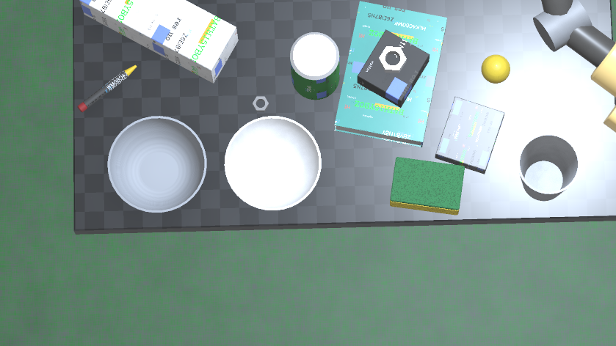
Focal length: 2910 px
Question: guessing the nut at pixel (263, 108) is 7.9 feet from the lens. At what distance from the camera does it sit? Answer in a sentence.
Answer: Along the camera's viewing axis, the nut at pixel (263, 108) is 13 feet out.

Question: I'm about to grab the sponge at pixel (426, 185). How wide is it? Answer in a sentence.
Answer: In reality, the sponge at pixel (426, 185) is 0.3 feet wide.

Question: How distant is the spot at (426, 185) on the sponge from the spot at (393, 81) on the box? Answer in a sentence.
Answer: From the spot at (393, 81) on the box to the spot at (426, 185) on the sponge it is 0.5 feet.

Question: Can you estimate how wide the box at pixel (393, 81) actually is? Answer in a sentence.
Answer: The box at pixel (393, 81) has a width of 0.2 feet.

